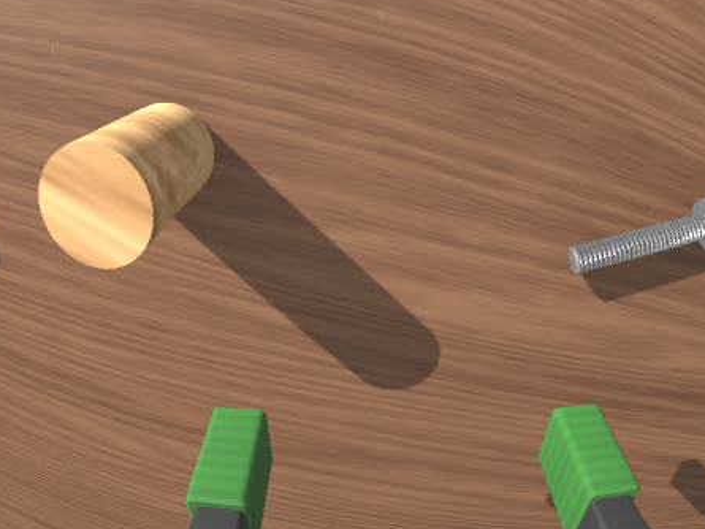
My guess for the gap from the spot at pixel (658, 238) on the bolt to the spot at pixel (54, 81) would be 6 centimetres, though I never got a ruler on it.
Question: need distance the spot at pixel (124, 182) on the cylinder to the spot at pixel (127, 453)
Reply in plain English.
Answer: It's about 14 centimetres.

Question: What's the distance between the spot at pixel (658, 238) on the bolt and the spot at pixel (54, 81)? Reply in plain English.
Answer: It's about 17 centimetres.

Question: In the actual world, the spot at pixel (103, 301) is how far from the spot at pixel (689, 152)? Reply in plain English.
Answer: My estimate is 18 centimetres.

